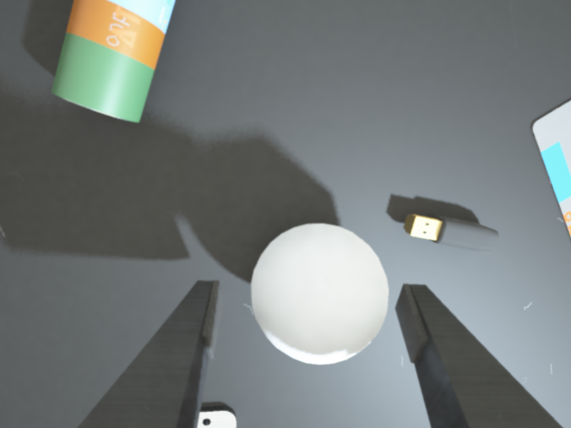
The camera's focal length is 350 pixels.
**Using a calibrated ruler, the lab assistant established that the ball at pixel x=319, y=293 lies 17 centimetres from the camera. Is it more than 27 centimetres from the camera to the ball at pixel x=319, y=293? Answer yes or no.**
no

